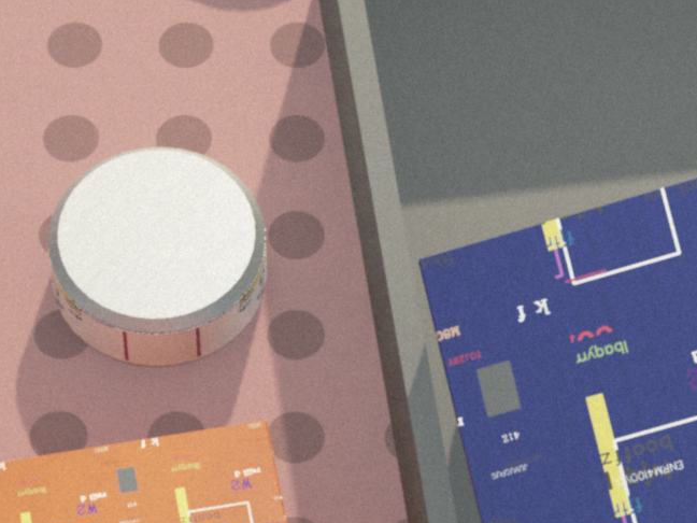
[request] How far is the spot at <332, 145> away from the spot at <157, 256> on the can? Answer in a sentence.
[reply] A string stretched from the spot at <157, 256> on the can to the spot at <332, 145> would measure 11 centimeters.
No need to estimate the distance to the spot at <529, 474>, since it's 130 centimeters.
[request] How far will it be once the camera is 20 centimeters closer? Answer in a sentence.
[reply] Going by the figure you gave, it's 110 centimeters.
